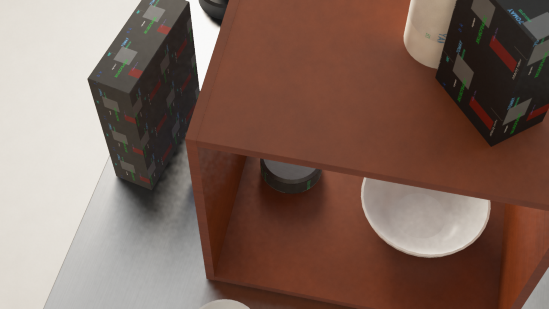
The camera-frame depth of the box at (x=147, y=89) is 1034 millimeters.
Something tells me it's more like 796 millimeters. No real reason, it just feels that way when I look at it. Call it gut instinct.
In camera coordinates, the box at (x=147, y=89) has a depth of 1034 millimeters.
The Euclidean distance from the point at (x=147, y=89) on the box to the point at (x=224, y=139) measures 241 millimeters.
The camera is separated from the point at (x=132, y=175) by 1162 millimeters.
